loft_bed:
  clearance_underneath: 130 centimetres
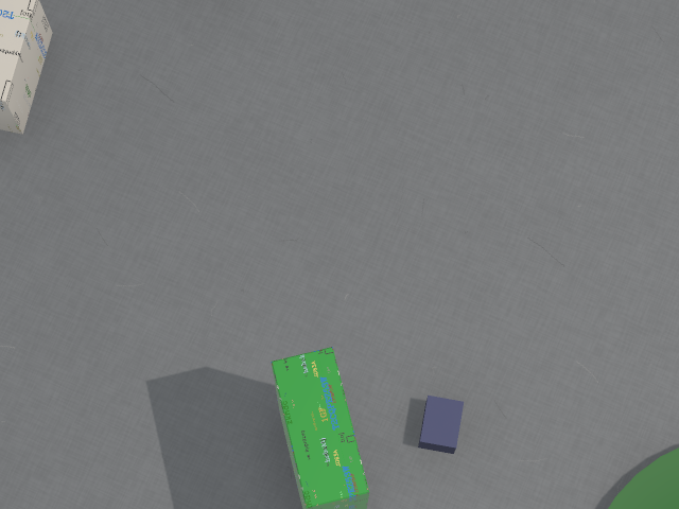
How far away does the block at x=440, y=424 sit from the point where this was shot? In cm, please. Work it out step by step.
Actual size ≈ 2.6 cm
Opposite edges: (422, 421), (459, 427)
Size in the image = √((459 − 422)² + (427 − 421)²) = 37 px
Focal length ≈ 1650 px
Depth = focal length × actual size ÷ size in the image = 1650 × 2.6 ÷ 37 = 115.9 cm
